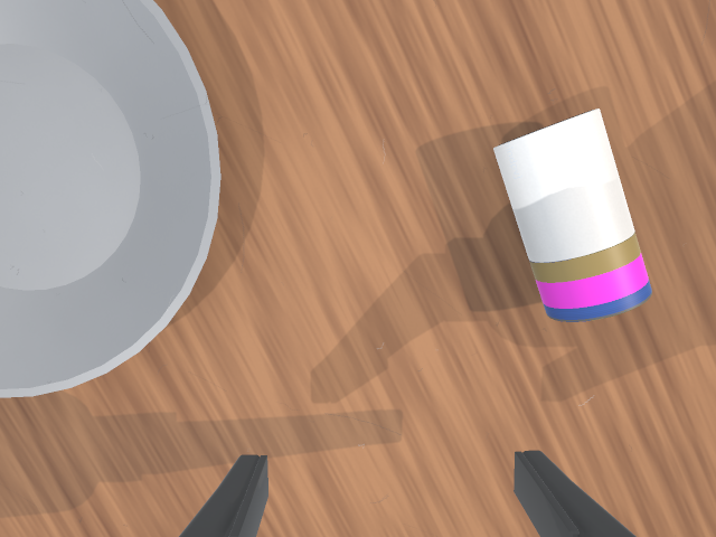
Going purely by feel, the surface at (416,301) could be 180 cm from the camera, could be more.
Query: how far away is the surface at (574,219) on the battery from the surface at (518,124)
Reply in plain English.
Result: A string stretched from the surface at (574,219) on the battery to the surface at (518,124) would measure 4.6 cm.
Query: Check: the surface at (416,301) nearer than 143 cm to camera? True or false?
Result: true
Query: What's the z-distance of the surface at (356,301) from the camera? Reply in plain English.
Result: The z-distance from the camera to the surface at (356,301) is 17.6 cm.
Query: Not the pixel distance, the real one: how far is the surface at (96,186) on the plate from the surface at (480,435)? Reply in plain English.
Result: The distance from the surface at (96,186) on the plate to the surface at (480,435) is 16.9 cm.
